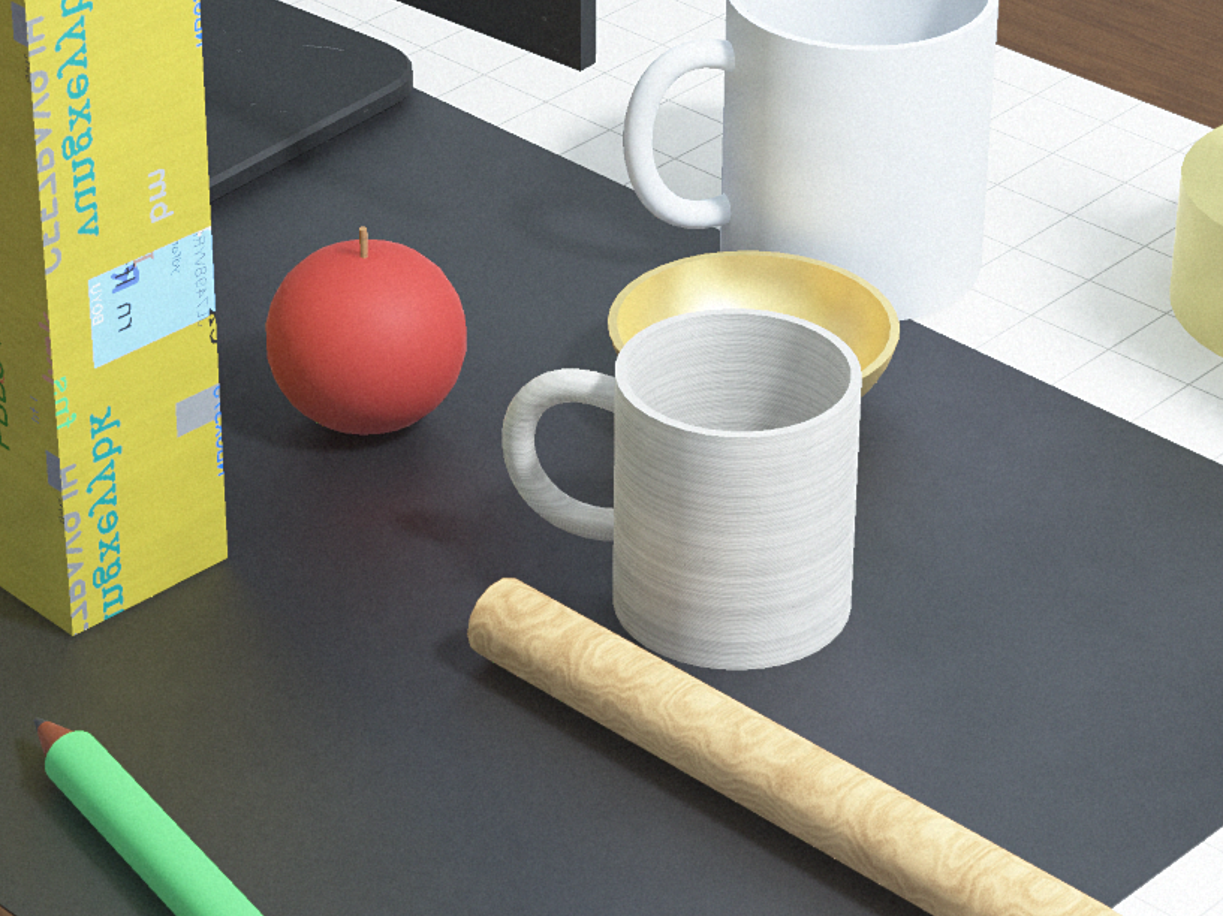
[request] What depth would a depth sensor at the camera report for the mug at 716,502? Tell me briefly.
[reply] About 114 cm.
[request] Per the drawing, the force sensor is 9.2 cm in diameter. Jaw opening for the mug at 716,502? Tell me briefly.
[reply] Just about 10.8 cm.
